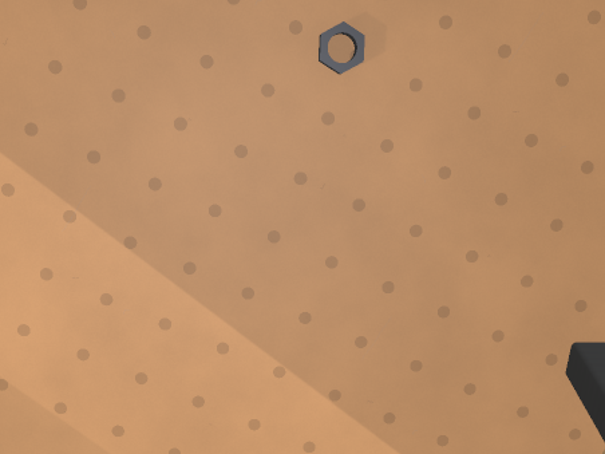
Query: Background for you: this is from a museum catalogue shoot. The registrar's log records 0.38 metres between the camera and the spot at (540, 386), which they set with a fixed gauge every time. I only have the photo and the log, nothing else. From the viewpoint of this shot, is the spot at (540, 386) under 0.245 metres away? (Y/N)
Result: N.
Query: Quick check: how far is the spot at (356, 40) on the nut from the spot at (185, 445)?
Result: Roughly 0.21 metres.
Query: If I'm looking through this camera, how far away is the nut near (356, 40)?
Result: Roughly 0.338 metres.
